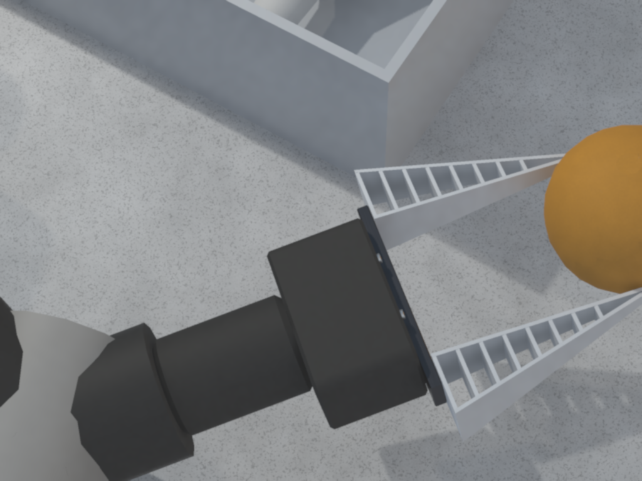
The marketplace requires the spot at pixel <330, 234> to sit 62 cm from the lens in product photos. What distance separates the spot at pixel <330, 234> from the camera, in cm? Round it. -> 67
